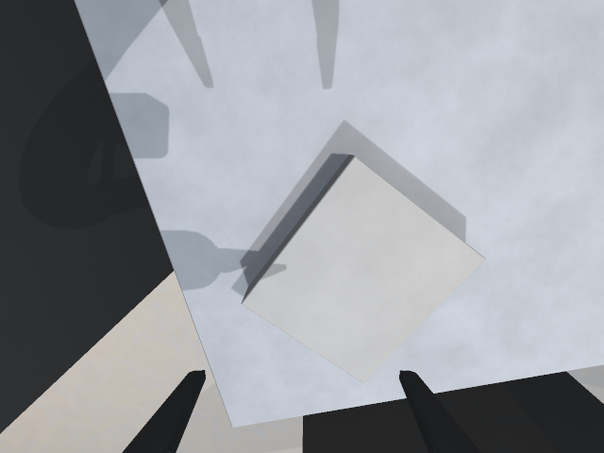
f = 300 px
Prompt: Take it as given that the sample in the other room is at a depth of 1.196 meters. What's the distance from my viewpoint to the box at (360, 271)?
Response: About 0.234 meters from the camera.

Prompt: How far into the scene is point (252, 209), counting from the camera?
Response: That's 0.255 meters.

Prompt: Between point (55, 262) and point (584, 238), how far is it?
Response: About 0.75 meters, straight-line.

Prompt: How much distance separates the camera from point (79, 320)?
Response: It's 0.569 meters away.

